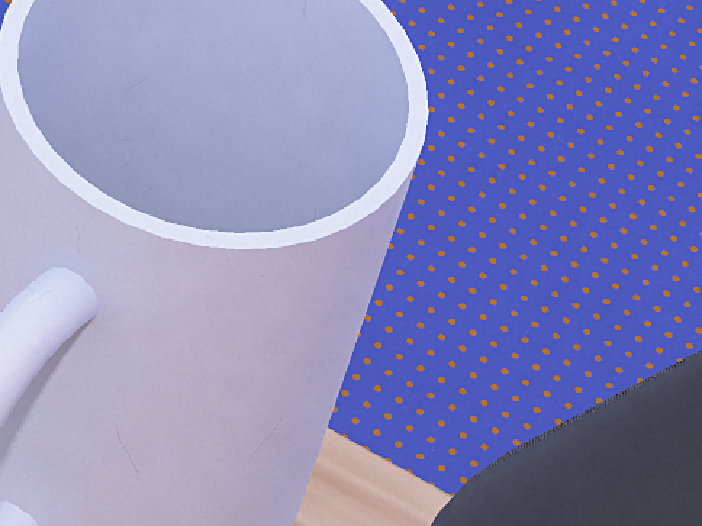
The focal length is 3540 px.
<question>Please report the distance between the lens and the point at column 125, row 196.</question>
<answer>603 millimetres</answer>
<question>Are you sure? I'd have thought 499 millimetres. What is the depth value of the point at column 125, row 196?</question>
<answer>603 millimetres</answer>
